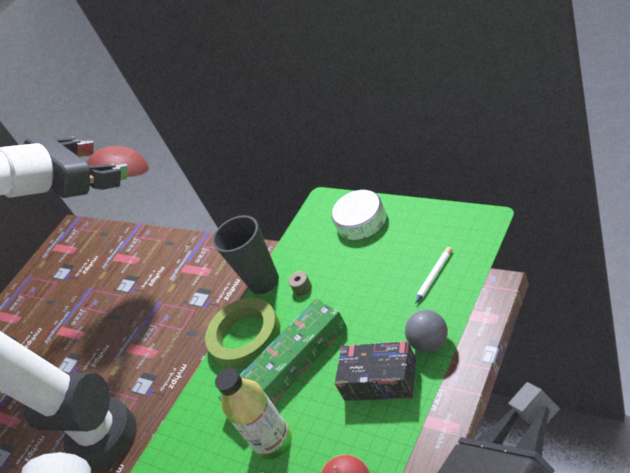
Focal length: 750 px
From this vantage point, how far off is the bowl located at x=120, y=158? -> Along the camera's viewing axis, the bowl located at x=120, y=158 is 112 centimeters out.
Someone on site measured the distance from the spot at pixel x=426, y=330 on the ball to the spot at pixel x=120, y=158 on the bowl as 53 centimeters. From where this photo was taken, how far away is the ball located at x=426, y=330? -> The ball located at x=426, y=330 has a depth from the camera of 98 centimeters.
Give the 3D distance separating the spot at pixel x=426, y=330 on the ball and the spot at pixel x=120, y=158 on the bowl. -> Measured in 3D, the distance from the spot at pixel x=426, y=330 on the ball to the spot at pixel x=120, y=158 on the bowl is 53 centimeters.
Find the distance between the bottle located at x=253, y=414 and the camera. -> The bottle located at x=253, y=414 is at a depth of 92 centimeters.
